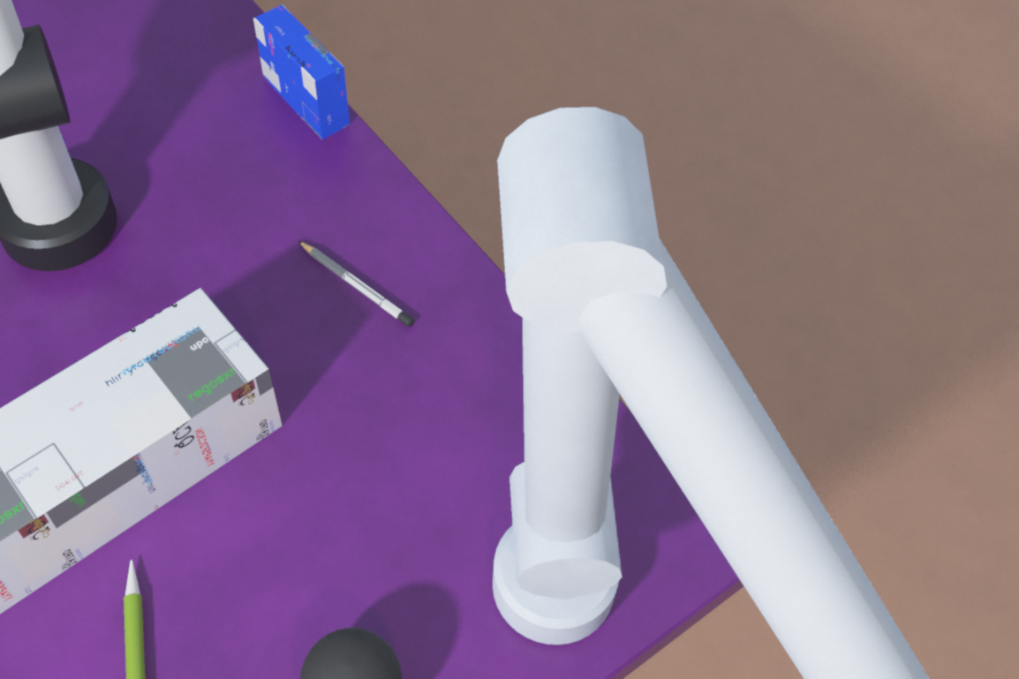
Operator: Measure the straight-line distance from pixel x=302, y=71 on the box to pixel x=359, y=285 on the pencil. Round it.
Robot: Roughly 17cm in a straight line.
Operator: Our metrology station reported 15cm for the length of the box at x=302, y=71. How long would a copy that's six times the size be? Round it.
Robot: It works out to 90cm.
